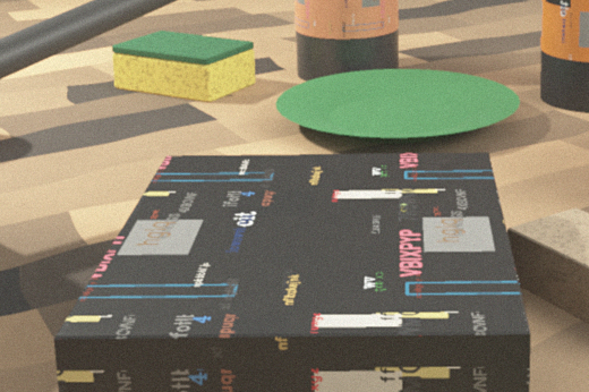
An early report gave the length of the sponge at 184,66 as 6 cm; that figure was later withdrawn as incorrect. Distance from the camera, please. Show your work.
True size ≈ 11.6 cm
Opposite edges: (112, 57), (254, 74)
Size in the image = √((254 - 112)² + (74 - 57)²) = 143 px
Focal length ≈ 1140 px
Distance = focal length · true size / size in the image = 1140 · 11.6 / 143 = 92.5 cm
